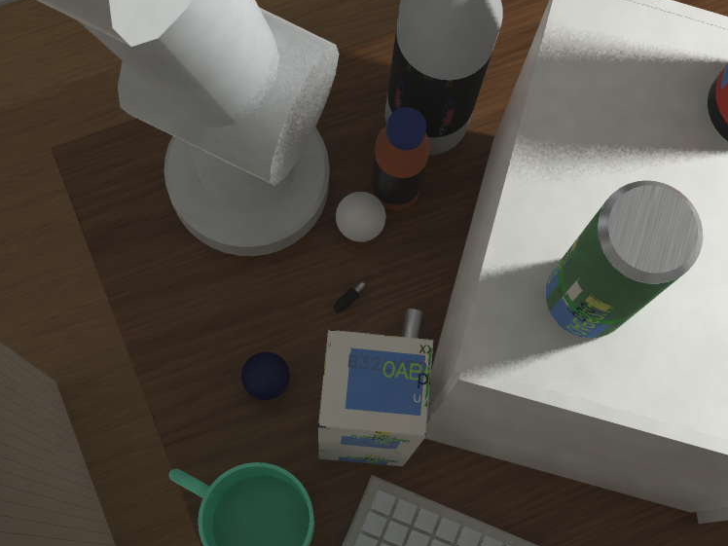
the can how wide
50 mm.
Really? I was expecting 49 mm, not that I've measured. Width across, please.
50 mm.
